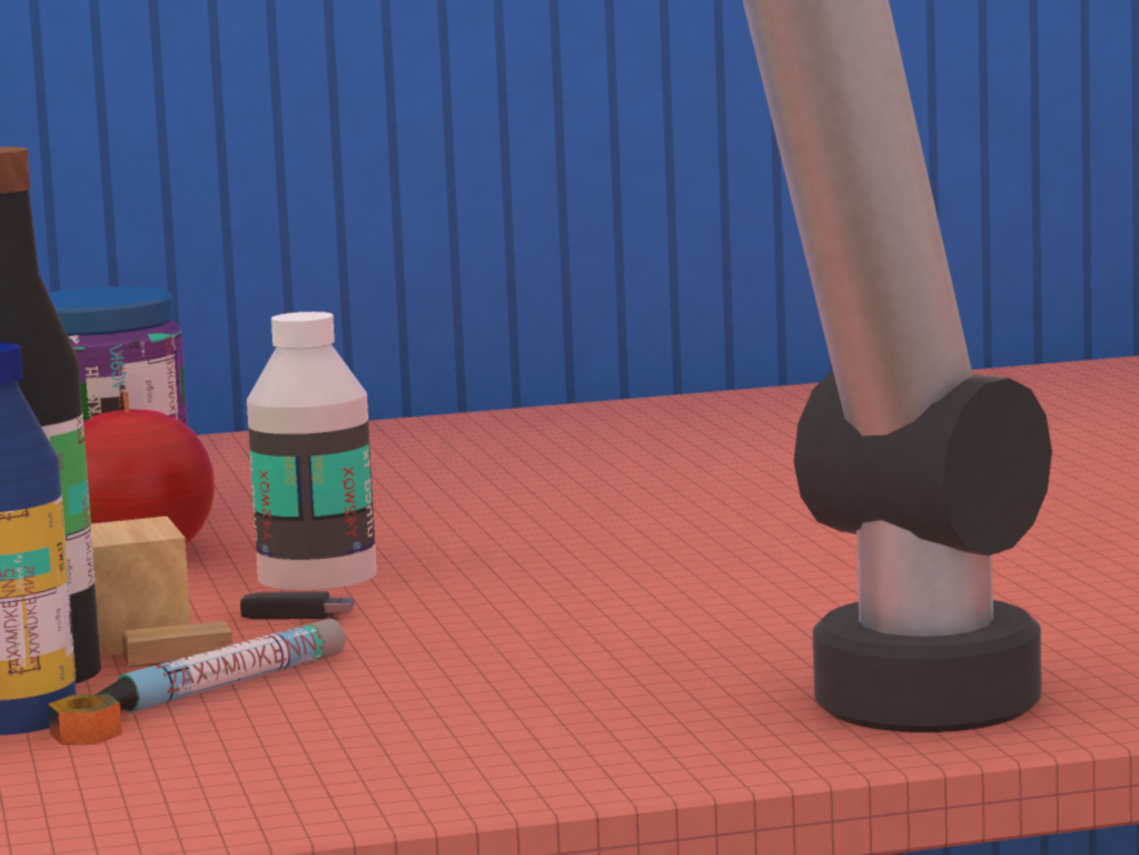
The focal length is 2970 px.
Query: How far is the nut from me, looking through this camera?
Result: Approx. 119.6 centimeters.
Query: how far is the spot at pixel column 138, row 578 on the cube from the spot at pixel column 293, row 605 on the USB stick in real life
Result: Approx. 8.2 centimeters.
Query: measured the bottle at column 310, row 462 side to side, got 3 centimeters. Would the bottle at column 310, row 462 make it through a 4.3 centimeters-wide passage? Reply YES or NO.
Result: YES.
